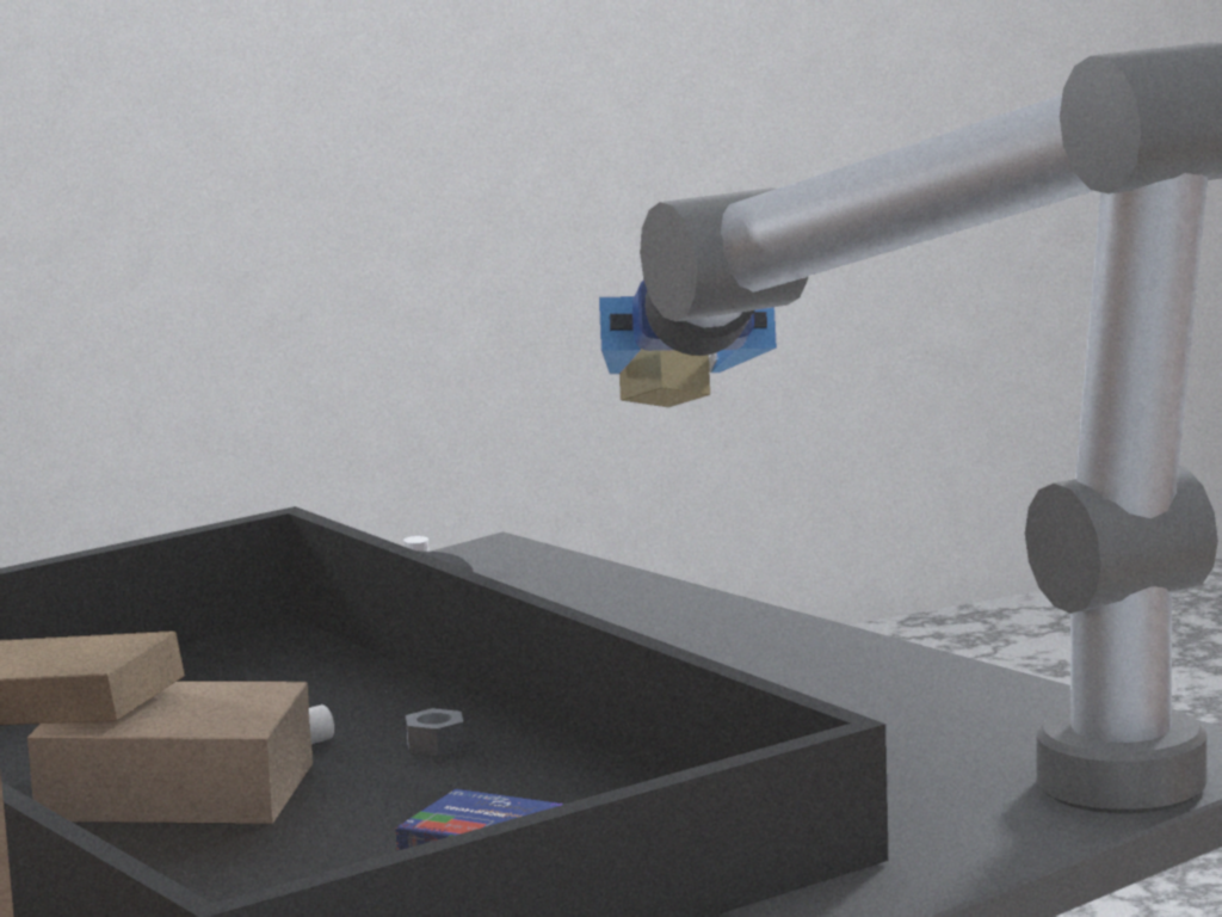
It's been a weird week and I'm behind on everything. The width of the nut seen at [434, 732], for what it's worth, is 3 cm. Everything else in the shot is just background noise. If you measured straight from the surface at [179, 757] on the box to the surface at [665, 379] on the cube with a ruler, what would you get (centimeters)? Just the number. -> 50
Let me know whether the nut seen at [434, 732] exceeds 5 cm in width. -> No
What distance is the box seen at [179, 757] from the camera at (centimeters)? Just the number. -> 169
